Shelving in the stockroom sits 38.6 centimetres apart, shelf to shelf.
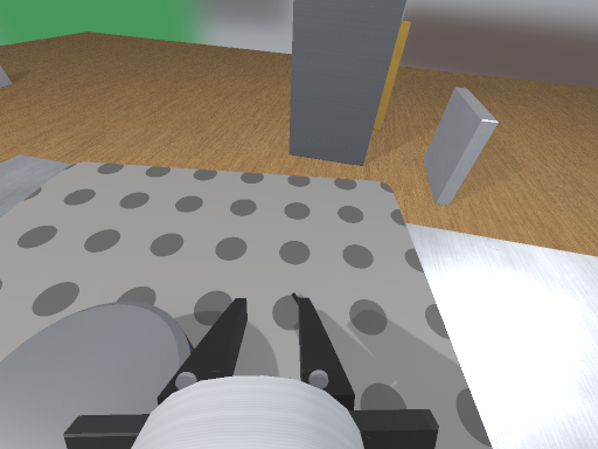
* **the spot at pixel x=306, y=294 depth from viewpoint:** 17.6 centimetres.
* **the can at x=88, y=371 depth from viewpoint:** 10.5 centimetres.
